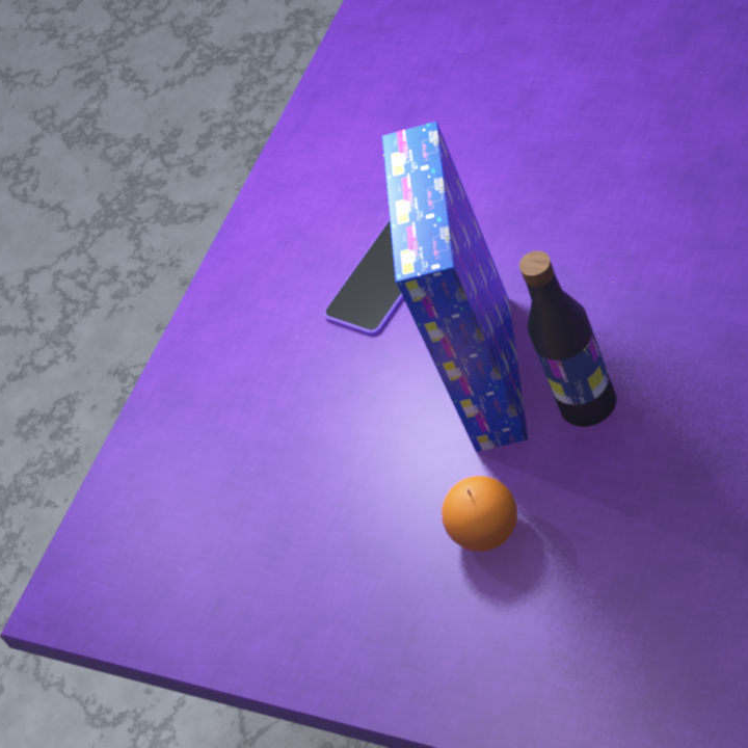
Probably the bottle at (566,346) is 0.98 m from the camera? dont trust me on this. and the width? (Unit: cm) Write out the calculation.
Depth ≈ 201.7 cm
Opposite edges: (535, 348), (591, 327)
Apparent size = √((591 − 535)² + (348 − 327)²) = 60 px
Focal length ≈ 2070 px
Actual size = depth × apparent size / focal length = 201.7 × 60 / 2070 = 5.8 cm
